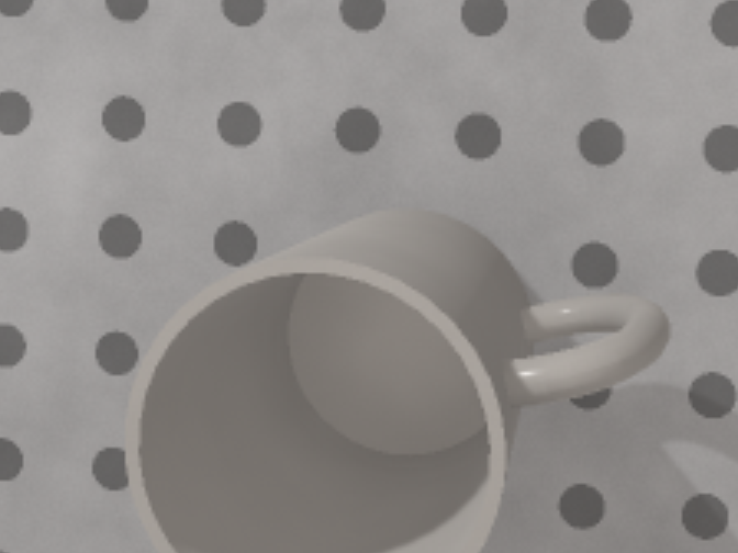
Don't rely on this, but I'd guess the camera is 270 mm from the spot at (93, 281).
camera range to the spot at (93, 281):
337 mm.
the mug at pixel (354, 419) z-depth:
322 mm.
